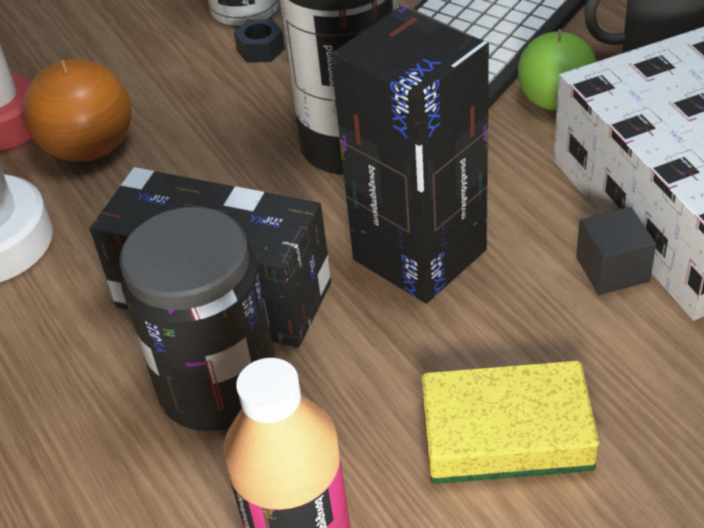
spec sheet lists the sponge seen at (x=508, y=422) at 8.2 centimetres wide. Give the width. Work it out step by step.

Actual size = 8.2 cm (from the question)
So the width is 8.2 cm.
